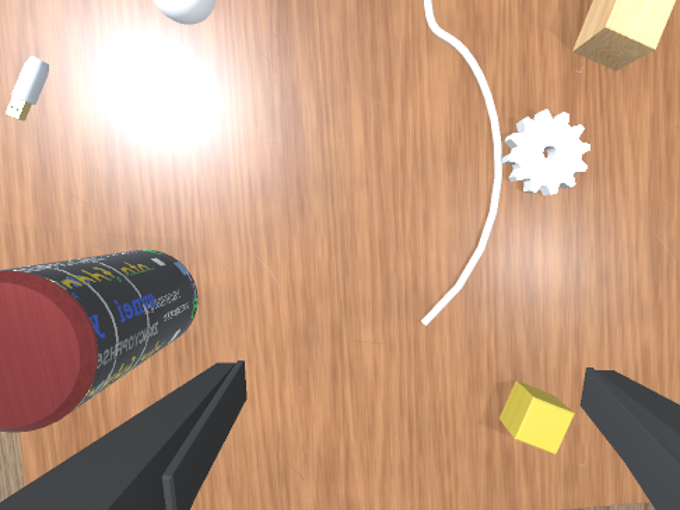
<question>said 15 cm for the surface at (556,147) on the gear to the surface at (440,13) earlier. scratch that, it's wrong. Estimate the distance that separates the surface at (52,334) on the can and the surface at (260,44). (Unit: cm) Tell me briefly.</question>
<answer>roughly 20.9 cm</answer>
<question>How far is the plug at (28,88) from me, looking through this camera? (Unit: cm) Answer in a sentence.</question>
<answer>The camera is 27.5 cm from the plug at (28,88).</answer>
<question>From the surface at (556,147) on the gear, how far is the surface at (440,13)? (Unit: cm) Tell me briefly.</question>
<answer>About 11.9 cm apart.</answer>
